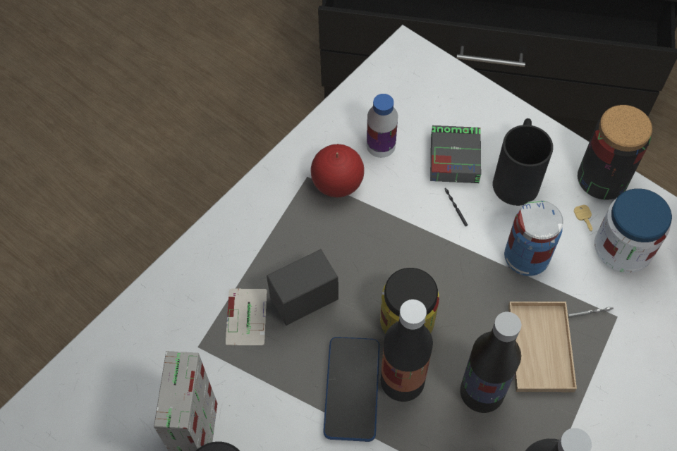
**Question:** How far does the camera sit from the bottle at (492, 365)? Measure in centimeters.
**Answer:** 112.2

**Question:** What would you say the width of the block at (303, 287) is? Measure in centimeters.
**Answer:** 9.3

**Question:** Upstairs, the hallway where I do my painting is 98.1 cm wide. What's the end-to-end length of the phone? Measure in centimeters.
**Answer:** 14.1

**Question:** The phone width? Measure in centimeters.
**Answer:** 6.8

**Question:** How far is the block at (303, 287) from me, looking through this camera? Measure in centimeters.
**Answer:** 126.4

